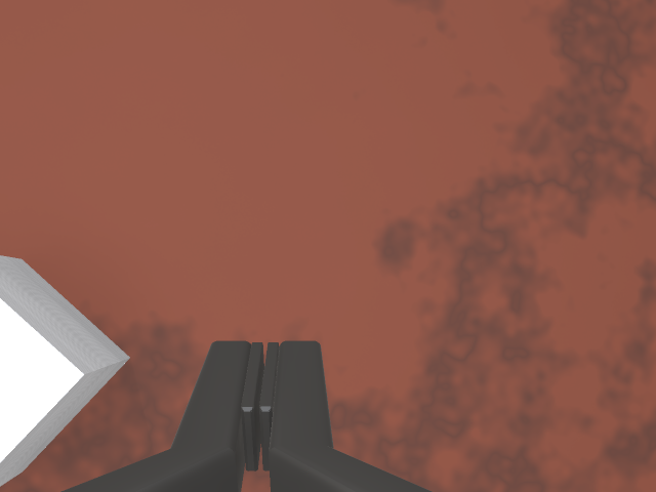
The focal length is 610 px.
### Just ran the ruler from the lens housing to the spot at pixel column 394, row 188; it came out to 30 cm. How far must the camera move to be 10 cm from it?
That comes to 20 cm.

